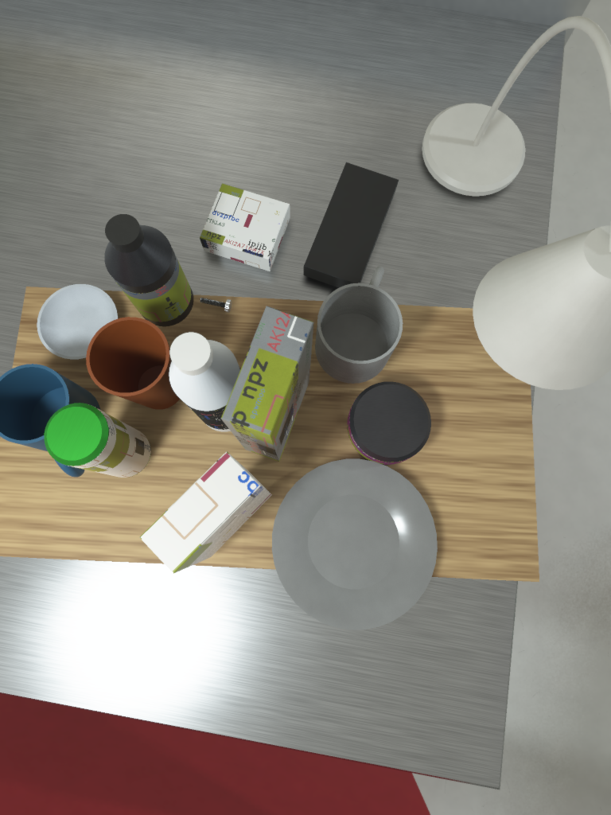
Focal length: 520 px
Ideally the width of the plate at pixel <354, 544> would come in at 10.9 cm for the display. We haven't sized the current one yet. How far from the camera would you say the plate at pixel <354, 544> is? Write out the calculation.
Actual size ≈ 16.8 cm
Endpoints: (272, 544), (437, 544)
Apparent size = 437 - 272 = 165 px
Distance = focal length × actual size / apparent size = 520 × 16.8 / 165 = 52.9 cm
